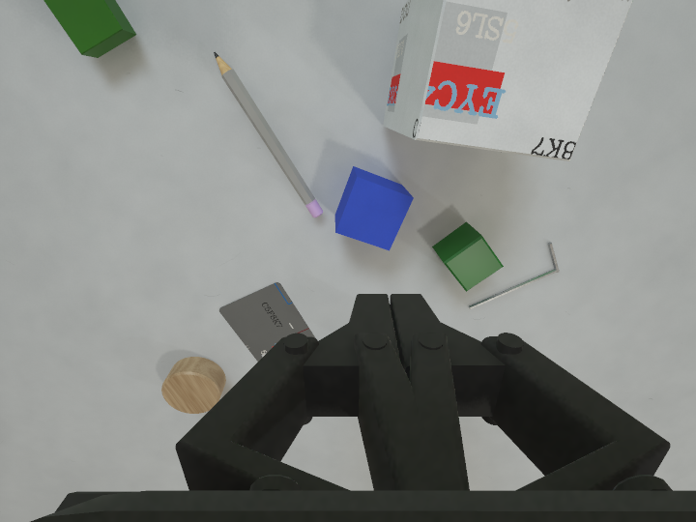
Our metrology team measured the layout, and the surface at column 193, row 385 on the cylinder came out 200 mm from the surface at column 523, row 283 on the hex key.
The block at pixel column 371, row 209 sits 147 mm from the camera.
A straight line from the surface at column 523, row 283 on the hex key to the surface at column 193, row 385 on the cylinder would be 200 mm long.
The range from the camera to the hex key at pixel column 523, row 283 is 196 mm.
